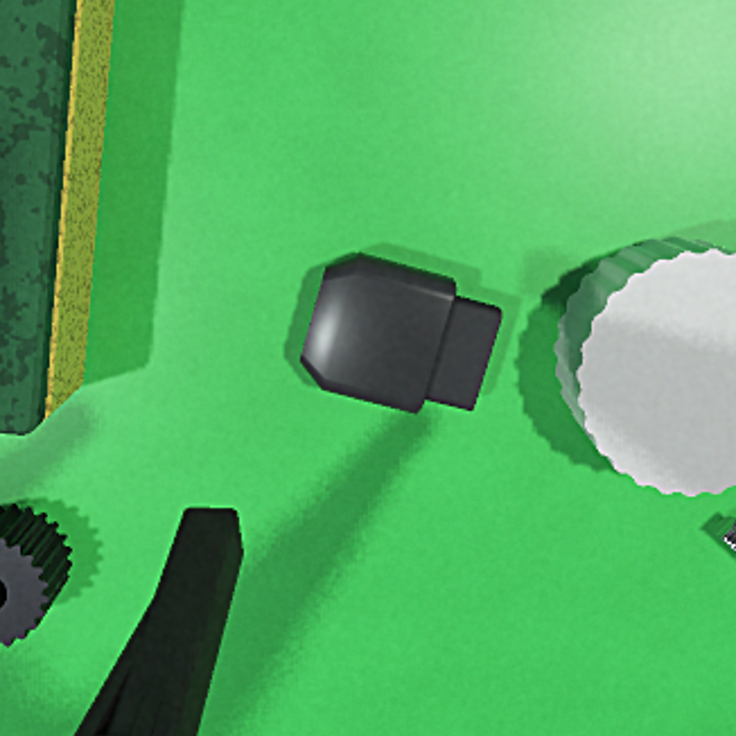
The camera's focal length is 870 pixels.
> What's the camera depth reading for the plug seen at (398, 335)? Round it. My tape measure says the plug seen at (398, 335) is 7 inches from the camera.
7 inches
